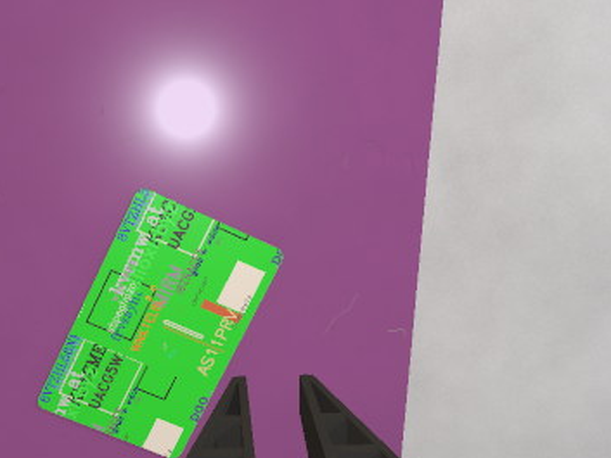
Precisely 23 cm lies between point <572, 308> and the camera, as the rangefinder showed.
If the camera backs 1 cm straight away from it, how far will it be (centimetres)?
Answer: 24 cm
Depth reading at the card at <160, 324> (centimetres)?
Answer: 20 cm
